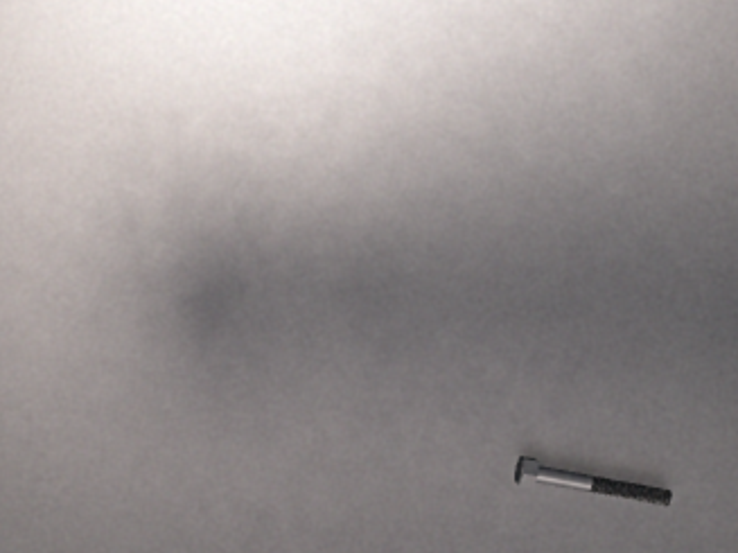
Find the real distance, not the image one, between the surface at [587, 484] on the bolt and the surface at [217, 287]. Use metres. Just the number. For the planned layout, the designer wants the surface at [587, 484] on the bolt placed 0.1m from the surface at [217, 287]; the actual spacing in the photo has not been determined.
0.07
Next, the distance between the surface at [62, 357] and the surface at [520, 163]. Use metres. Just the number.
0.08
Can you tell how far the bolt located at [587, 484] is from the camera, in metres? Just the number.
0.19
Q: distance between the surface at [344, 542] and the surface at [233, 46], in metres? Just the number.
0.09
